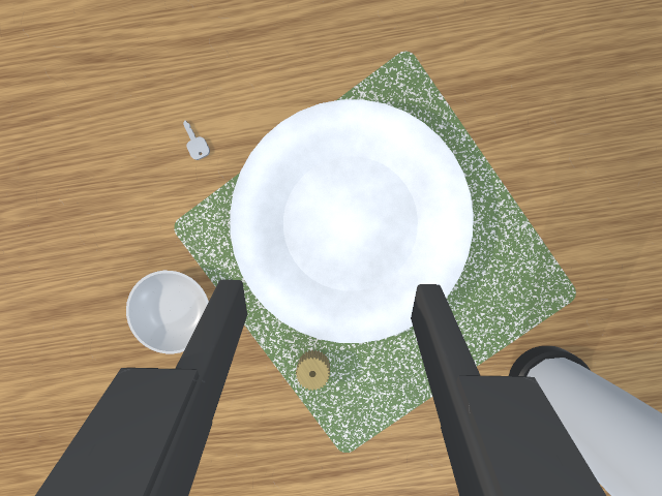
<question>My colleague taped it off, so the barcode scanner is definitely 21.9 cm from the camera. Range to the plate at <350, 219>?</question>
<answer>37.6 cm</answer>
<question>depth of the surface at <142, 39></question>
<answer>37 cm</answer>
